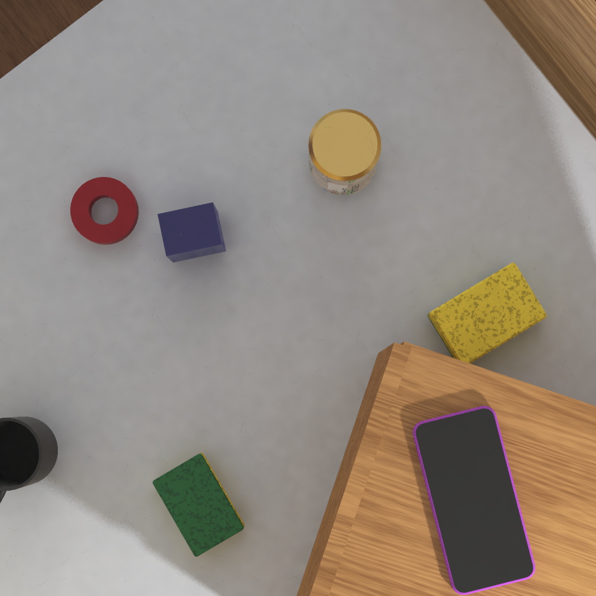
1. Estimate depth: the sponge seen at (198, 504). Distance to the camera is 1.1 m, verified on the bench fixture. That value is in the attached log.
1.1 m
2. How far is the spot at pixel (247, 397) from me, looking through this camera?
1.125 m
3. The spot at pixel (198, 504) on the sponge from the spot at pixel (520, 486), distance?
0.308 m
